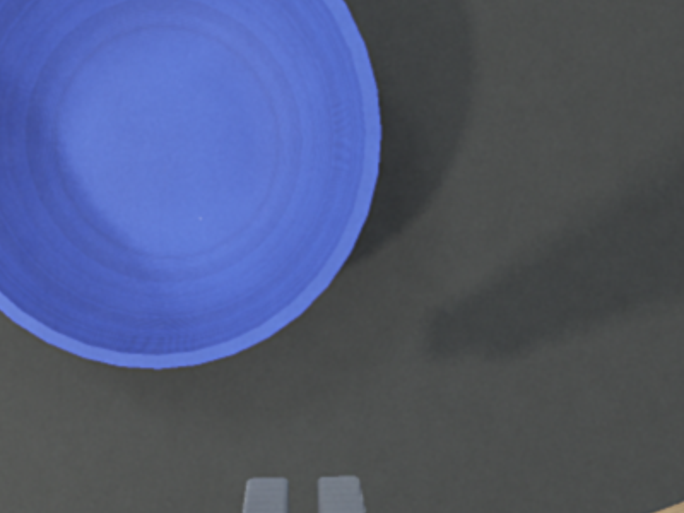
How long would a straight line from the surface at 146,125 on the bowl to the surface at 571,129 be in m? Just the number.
0.103
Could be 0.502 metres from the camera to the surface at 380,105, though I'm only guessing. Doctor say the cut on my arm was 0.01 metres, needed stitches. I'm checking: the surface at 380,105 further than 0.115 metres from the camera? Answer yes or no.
yes
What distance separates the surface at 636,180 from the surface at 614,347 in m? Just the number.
0.042
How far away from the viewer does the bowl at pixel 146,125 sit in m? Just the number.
0.148
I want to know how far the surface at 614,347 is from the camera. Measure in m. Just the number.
0.166
